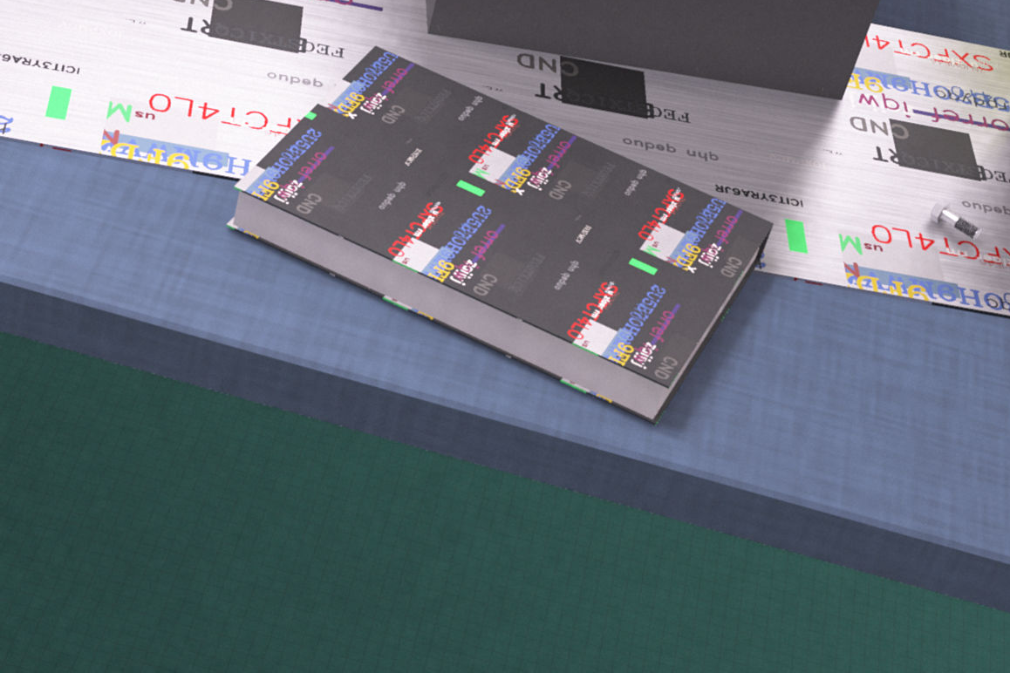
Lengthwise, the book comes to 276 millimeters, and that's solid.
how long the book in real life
From what you told me, 276 millimeters.
